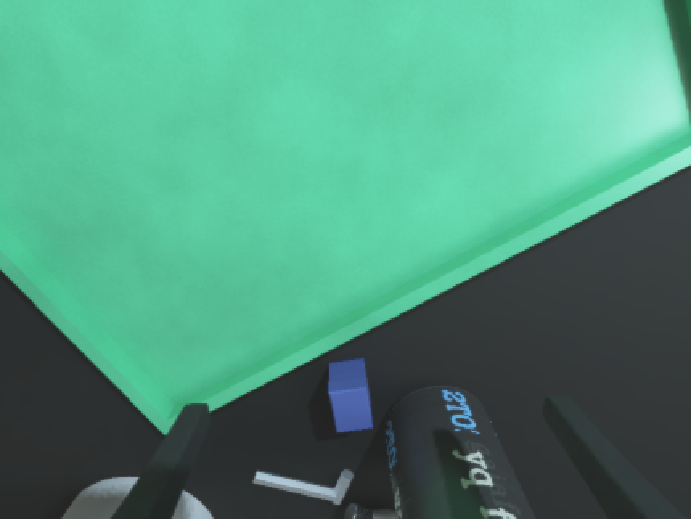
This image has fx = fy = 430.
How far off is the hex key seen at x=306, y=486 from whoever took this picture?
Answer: It's 22.7 centimeters away.
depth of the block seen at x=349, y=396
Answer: It's 18.3 centimeters away.
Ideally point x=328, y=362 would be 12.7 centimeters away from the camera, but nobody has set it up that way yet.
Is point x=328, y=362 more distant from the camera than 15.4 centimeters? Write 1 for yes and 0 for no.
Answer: 1
